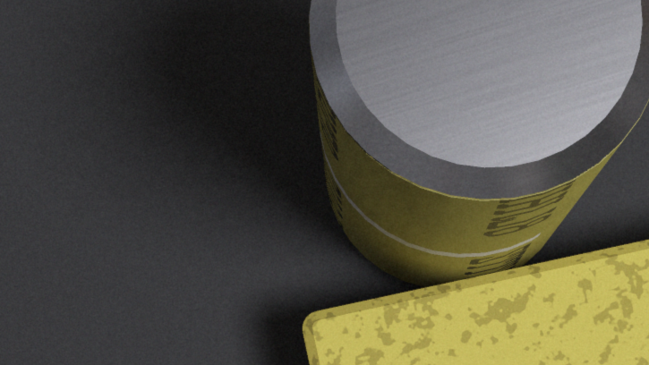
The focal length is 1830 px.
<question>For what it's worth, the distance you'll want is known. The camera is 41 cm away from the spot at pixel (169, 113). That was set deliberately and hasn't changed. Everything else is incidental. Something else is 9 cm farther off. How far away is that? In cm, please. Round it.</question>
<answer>50 cm</answer>
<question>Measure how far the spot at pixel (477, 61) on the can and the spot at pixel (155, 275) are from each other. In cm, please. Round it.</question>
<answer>15 cm</answer>
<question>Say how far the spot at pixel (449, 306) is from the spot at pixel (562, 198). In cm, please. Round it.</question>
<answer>8 cm</answer>
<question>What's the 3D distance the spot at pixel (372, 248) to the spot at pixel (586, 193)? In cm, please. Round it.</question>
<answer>6 cm</answer>
